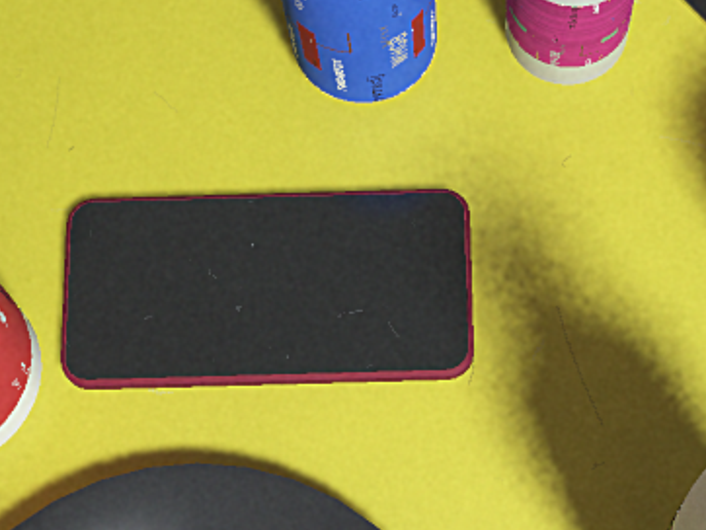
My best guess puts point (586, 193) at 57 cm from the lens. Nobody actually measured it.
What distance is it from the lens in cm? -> About 63.7 cm
